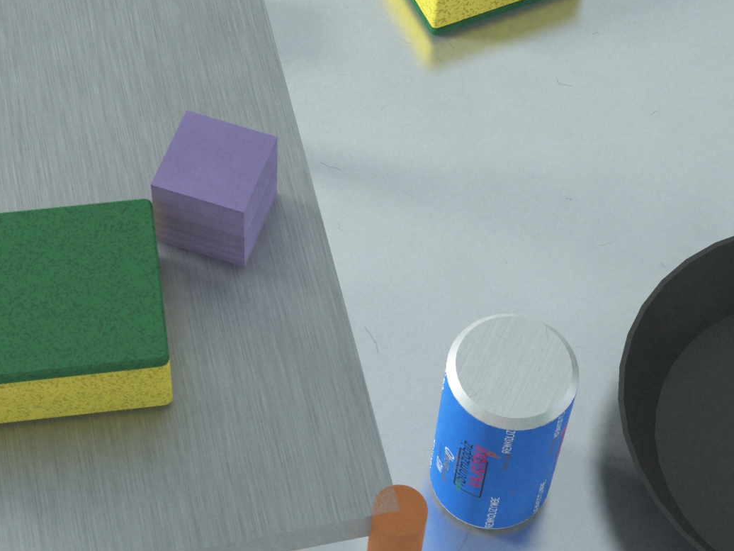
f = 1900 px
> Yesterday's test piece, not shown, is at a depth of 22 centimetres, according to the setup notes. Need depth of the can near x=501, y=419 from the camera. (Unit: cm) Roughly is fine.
Roughly 93 centimetres
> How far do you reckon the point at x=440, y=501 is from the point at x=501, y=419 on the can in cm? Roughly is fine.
Roughly 12 centimetres
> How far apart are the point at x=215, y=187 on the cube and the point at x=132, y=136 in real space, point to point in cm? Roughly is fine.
Roughly 7 centimetres
